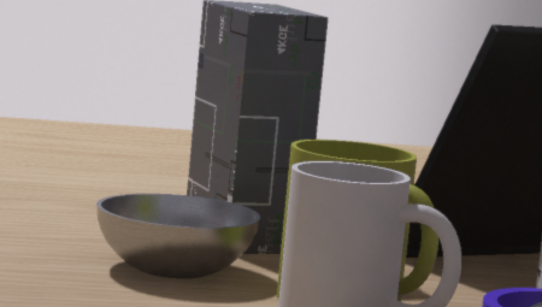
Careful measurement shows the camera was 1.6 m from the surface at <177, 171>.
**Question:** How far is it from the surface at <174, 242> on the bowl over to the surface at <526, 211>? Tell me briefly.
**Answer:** 0.34 m

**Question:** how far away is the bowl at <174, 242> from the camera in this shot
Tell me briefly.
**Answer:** Depth: 1.12 m.

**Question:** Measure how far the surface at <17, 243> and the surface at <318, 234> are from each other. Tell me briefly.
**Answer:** 0.32 m

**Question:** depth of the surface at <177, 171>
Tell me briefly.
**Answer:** The depth is 1.6 m.

